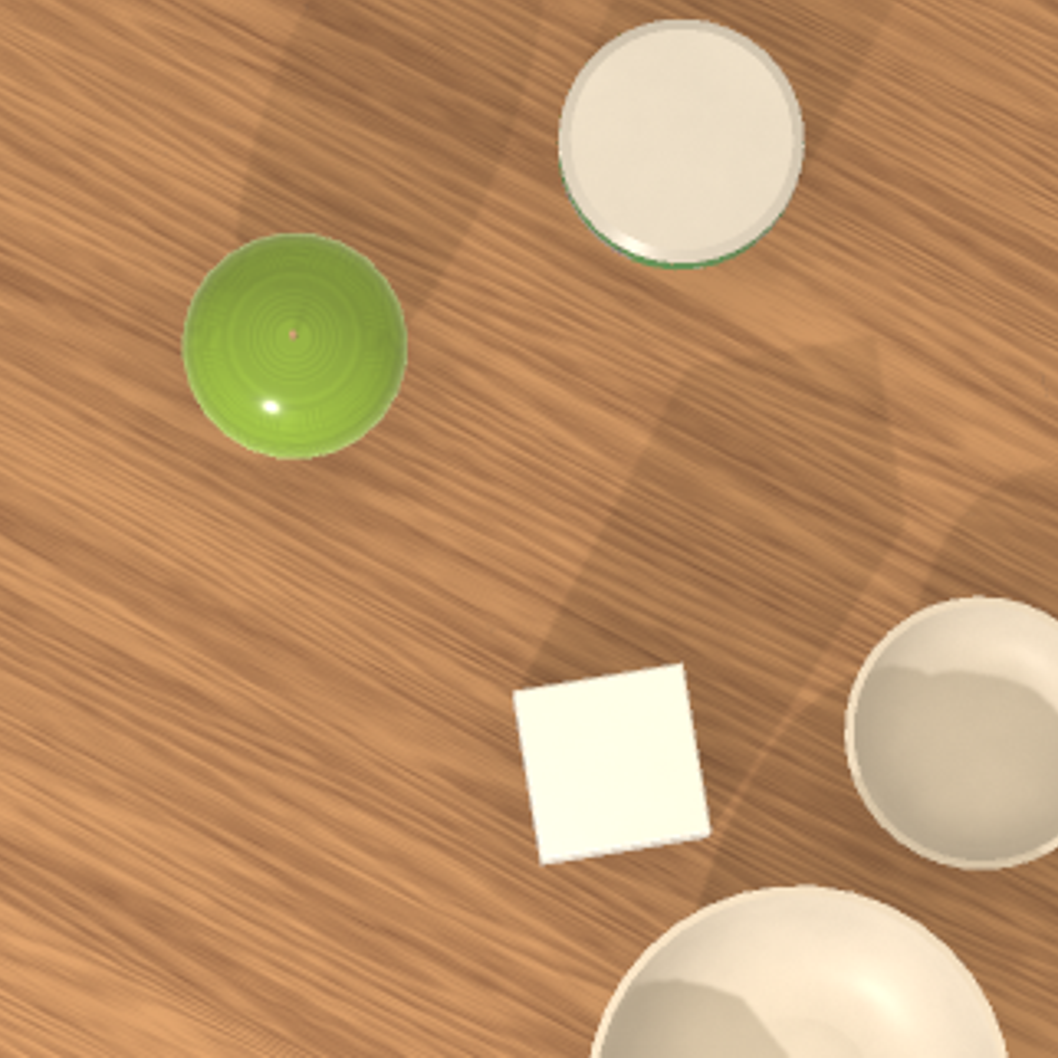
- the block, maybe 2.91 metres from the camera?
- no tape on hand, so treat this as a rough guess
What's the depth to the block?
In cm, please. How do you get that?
Real size ~ 5.8 cm
Endpoints: (526, 778), (695, 750)
Apparent size = sqrt((695 - 526)**2 + (778 - 750)**2) = 171 px
Focal length ~ 9750 px
Distance = focal length * real size / apparent size = 9750 * 5.8 / 171 = 330.7 cm
